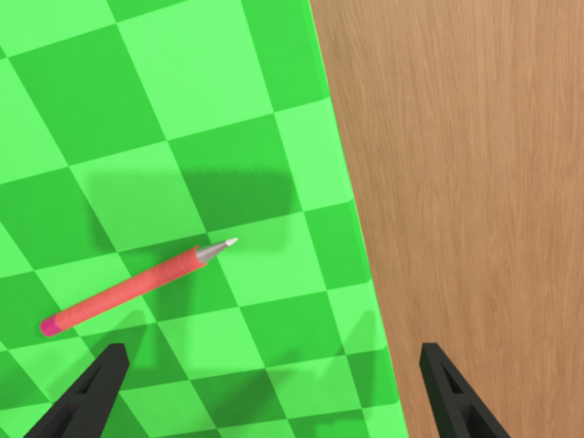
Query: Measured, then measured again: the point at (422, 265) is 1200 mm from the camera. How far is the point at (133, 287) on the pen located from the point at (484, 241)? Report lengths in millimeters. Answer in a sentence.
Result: The straight-line distance between the point at (133, 287) on the pen and the point at (484, 241) is 1129 mm.
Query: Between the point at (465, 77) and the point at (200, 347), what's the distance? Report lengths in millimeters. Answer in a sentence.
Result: As the crow flies, the point at (465, 77) to the point at (200, 347) is 926 mm.
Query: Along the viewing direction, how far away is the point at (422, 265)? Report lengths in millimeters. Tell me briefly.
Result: The point at (422, 265) sits 1200 mm from the camera.
